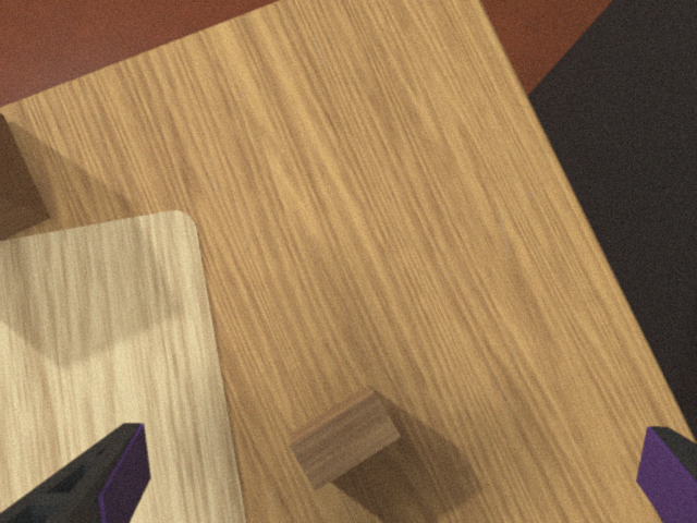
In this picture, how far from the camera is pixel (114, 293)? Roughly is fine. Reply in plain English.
Its depth is about 26 cm.
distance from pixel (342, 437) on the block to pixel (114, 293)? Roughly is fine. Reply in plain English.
Approximately 12 cm.
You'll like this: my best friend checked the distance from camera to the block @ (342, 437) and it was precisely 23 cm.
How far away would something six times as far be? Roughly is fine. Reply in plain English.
It works out to 138 cm.
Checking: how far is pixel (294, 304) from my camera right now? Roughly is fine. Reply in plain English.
The camera is 27 cm from pixel (294, 304).
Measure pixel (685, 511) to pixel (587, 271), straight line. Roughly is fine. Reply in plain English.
Straight line: 18 cm.
